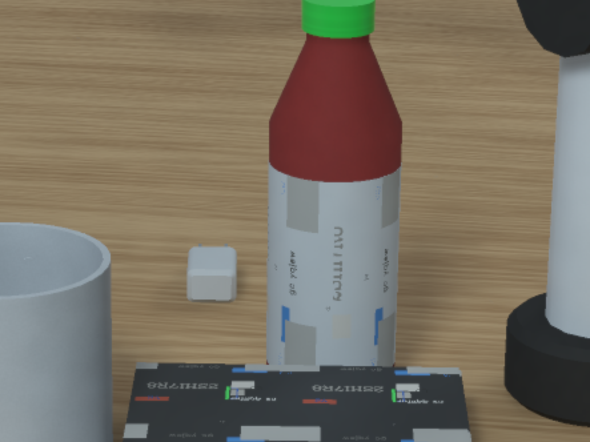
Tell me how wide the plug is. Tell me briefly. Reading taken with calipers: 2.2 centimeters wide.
2.2 centimeters wide.
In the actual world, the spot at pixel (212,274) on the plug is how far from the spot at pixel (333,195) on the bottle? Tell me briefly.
Straight line: 15.6 centimeters.
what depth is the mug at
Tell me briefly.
That's 85.1 centimeters.
